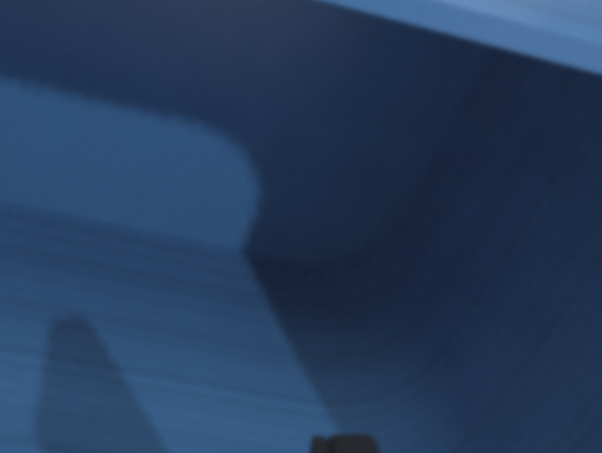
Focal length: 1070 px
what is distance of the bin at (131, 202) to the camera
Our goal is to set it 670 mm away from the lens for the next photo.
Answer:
Approximately 195 mm.
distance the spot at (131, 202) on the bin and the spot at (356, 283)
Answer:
Approximately 45 mm.
